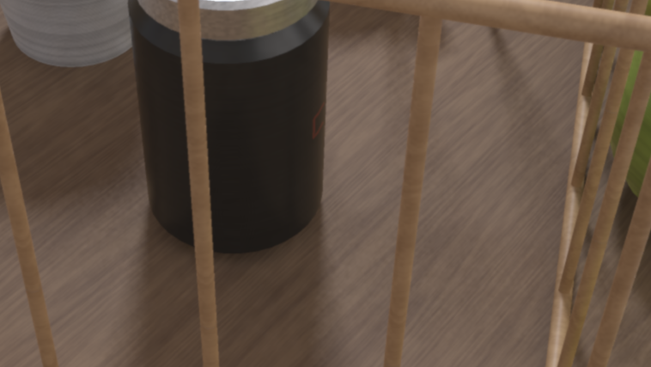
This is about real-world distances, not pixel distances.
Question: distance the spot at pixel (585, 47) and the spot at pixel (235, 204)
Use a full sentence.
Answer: The 3D distance between the spot at pixel (585, 47) and the spot at pixel (235, 204) comes to 0.185 m.

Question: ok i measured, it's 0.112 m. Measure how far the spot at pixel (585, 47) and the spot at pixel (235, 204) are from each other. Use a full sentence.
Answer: As the crow flies, the spot at pixel (585, 47) to the spot at pixel (235, 204) is 0.112 m.

